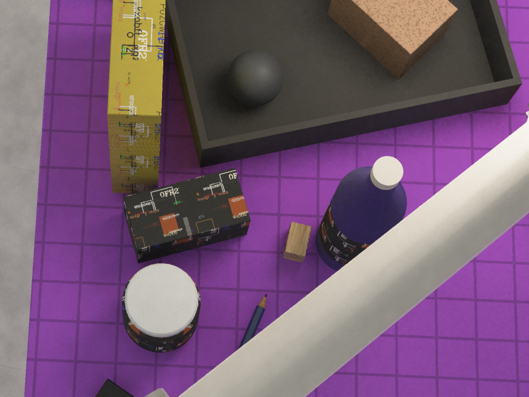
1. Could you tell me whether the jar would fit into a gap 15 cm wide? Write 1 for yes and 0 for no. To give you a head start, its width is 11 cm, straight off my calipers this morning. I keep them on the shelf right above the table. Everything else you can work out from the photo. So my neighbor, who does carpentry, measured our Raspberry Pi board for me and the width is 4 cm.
1
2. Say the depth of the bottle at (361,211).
about 205 cm
